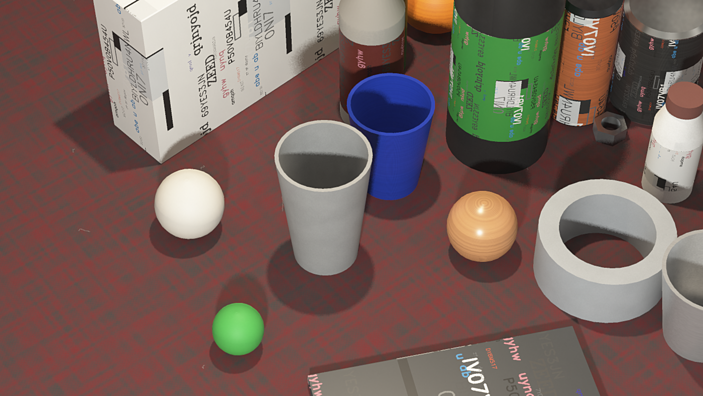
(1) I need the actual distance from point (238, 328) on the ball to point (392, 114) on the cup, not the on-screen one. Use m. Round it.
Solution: 0.24 m
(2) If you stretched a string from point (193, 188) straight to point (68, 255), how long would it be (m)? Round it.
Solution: 0.12 m
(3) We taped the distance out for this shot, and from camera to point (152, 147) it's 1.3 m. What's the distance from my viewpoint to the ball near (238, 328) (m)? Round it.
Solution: 1.15 m
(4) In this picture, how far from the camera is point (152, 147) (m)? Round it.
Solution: 1.3 m
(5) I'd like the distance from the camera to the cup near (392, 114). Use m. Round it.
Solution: 1.28 m
